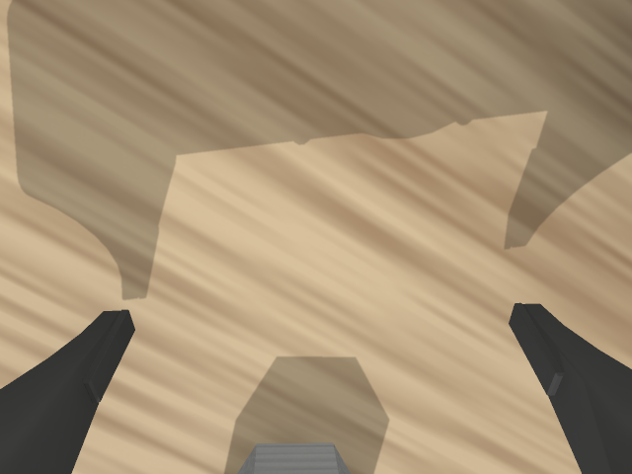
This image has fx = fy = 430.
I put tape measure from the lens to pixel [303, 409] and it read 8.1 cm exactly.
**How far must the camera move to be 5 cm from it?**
Going by the figure you gave, it's 3.1 cm.

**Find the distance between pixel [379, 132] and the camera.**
That's 7.4 cm.

